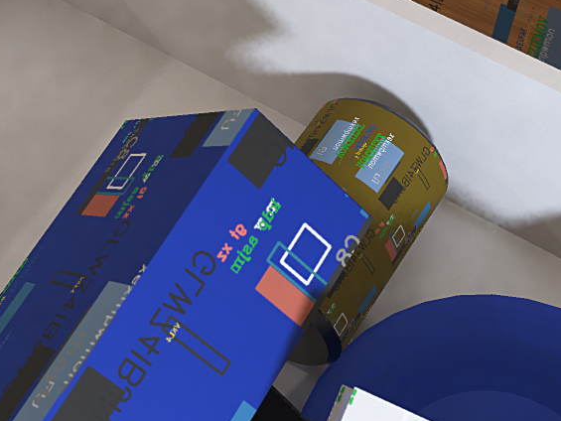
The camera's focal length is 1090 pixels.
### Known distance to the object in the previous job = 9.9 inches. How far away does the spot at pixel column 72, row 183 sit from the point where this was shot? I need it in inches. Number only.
22.5

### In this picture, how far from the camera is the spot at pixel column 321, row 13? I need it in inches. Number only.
20.1

